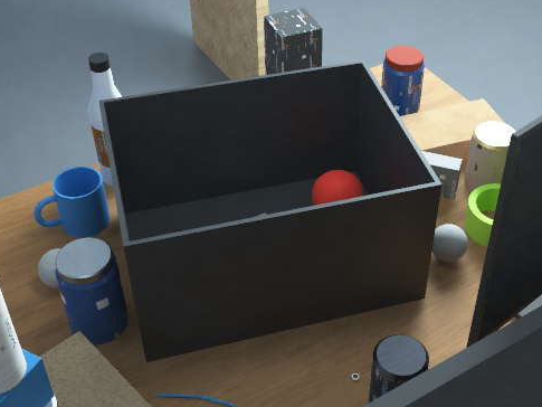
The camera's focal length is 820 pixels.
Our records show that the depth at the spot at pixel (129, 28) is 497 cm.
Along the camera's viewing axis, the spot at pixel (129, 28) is 497 cm out.
